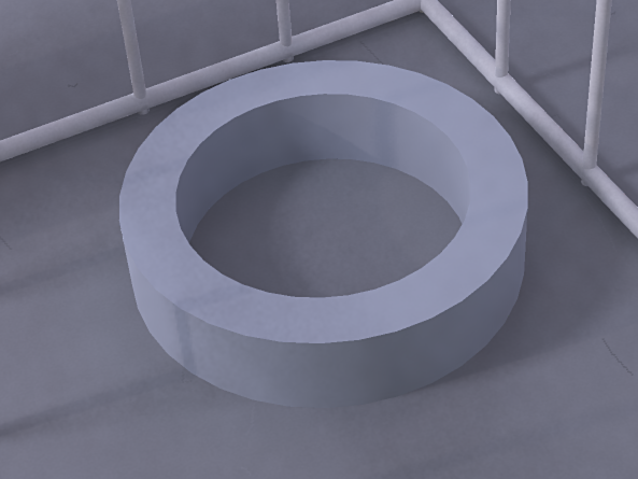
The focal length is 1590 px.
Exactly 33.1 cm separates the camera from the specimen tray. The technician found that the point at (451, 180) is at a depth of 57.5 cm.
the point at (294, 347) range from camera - 50.1 cm
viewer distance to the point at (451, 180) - 57.5 cm
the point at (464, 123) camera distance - 56.8 cm
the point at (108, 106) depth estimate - 62.2 cm
